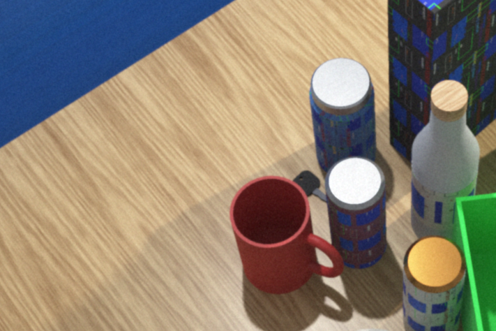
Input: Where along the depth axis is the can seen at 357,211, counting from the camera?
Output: Its depth is about 105.4 centimetres.
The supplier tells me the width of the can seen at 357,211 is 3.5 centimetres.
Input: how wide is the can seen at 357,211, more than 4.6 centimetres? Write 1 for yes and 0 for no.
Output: 0
